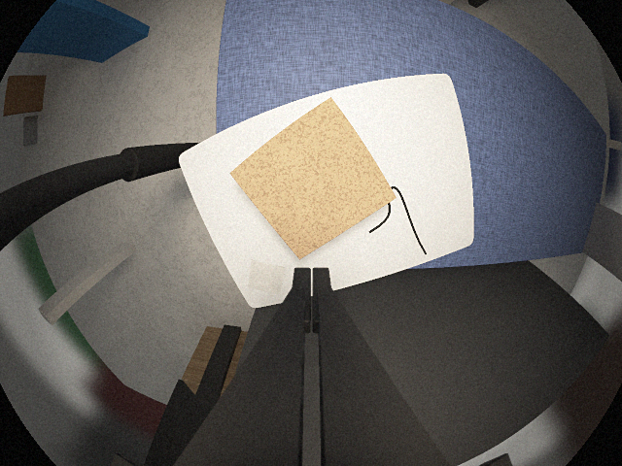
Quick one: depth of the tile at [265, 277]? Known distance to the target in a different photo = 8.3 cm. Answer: Its depth is about 51.5 cm.
